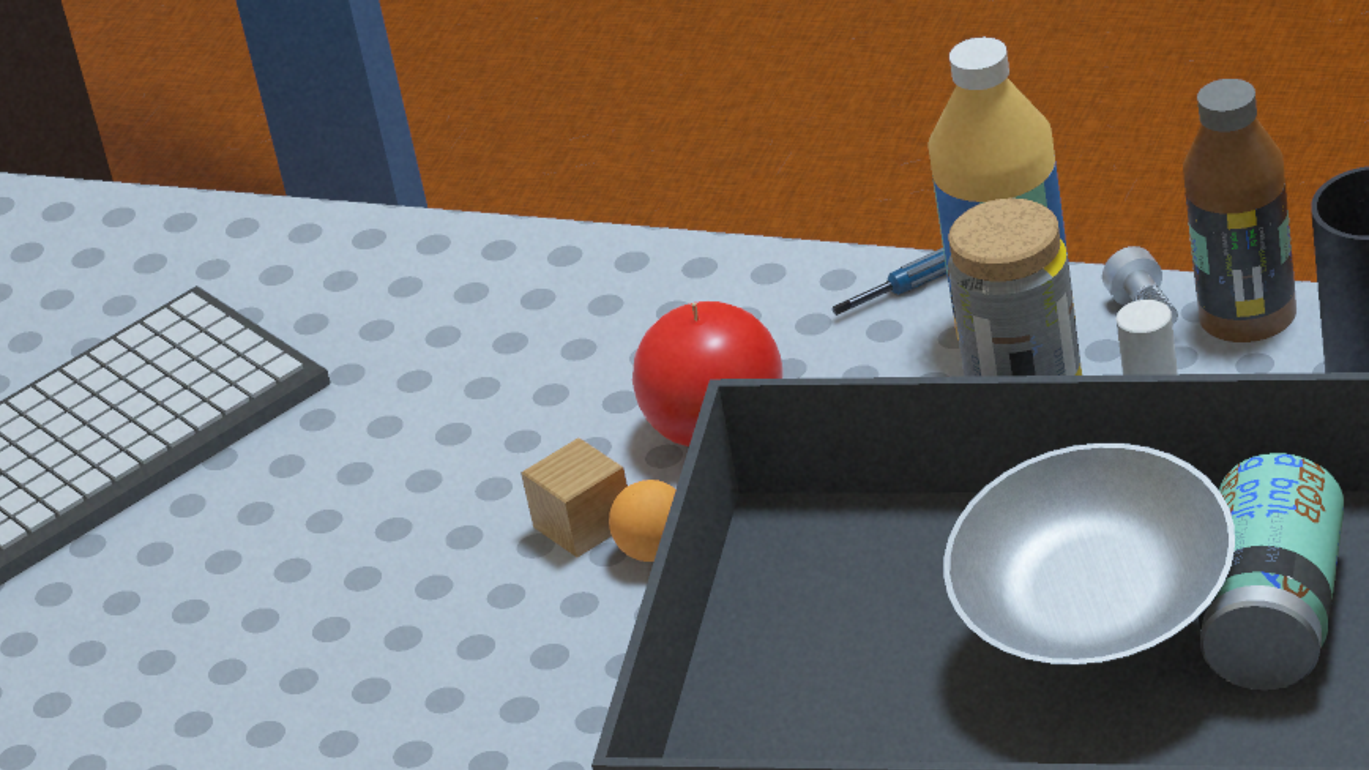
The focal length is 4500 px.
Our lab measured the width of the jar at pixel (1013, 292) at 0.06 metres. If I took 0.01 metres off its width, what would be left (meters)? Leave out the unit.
0.05
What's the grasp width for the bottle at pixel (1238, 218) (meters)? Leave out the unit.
0.05
